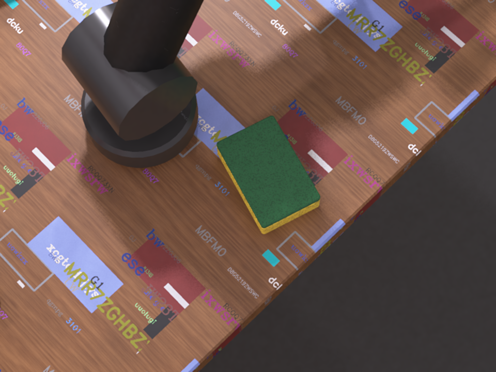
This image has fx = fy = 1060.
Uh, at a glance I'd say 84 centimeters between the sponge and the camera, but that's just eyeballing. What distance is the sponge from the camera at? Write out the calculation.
Real size ≈ 6.1 cm
Edge pixels: (238, 190), (297, 157)
Apparent size = √((297 - 238)² + (190 - 157)²) = 68 px
Depth = focal length · real size / apparent size = 1060 · 6.1 / 68 = 95.1 cm
